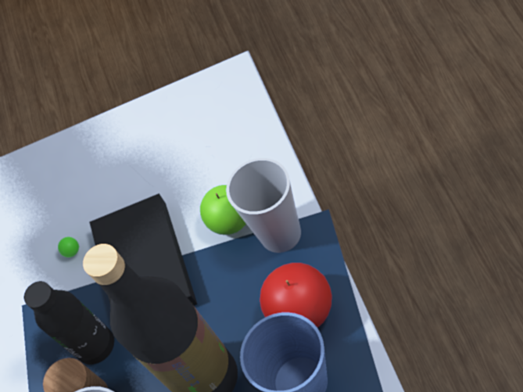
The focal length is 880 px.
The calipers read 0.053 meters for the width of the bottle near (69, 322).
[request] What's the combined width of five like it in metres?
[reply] 0.265
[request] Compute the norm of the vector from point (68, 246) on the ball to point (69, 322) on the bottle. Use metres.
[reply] 0.195
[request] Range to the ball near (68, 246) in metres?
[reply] 1.23
